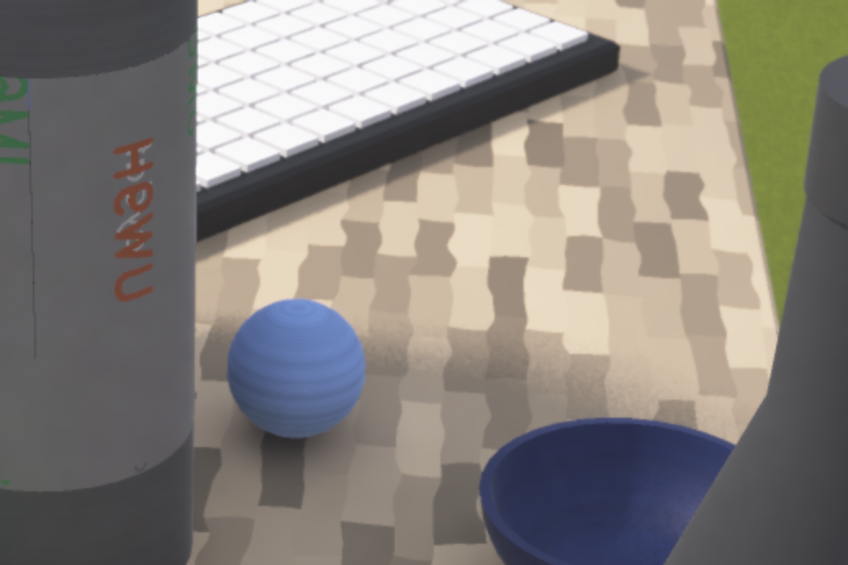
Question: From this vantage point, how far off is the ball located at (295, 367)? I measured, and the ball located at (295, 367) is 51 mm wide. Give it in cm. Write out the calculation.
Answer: Real size: about 5.1 cm (from the question)
Edges: (228, 367), (364, 367)
Size in pixels = 364 - 228 = 136 px
Focal length: about 2420 px
Distance from the camera = focal length * real size / size in pixels = 2420 * 5.1 / 136 = 90.8 cm
